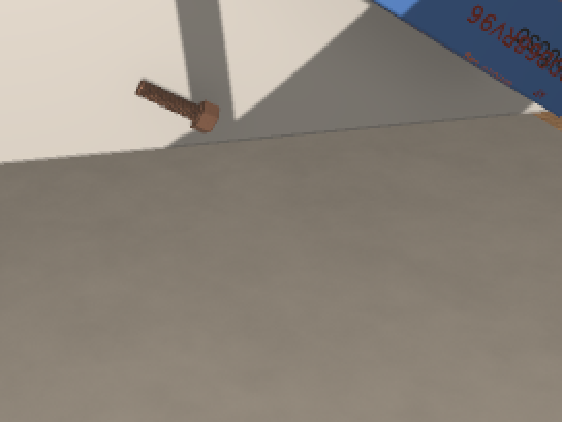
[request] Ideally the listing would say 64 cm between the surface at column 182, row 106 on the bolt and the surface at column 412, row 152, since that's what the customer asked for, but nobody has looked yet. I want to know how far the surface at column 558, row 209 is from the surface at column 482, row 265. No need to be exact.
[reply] It's about 16 cm.
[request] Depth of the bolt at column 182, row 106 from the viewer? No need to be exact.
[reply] The camera is 35 cm from the bolt at column 182, row 106.
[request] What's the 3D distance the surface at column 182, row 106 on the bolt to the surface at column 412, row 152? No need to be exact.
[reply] 77 cm or so.
